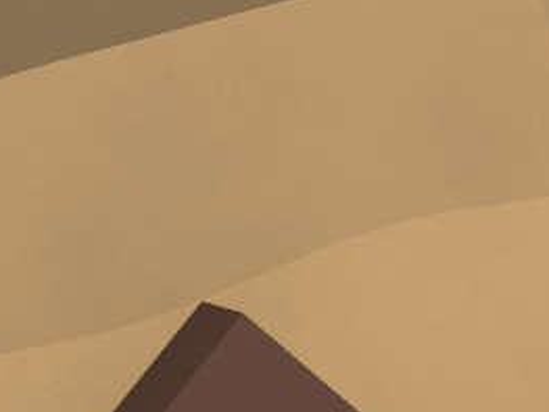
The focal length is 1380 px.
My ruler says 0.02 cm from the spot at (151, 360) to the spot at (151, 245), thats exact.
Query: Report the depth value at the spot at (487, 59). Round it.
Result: roughly 0.26 m
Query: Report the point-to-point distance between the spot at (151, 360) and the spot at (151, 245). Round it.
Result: About 0.02 m, going by the photo. Is 0.02 cm a typo?
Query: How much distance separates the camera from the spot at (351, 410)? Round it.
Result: roughly 0.22 m
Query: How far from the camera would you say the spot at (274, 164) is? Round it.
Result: roughly 0.24 m
